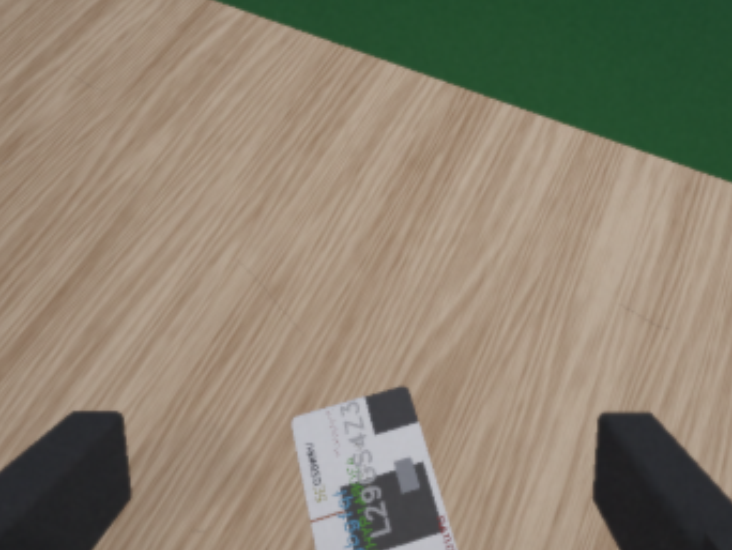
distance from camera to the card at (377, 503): 0.238 m
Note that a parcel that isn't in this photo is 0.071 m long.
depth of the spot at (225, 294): 0.284 m
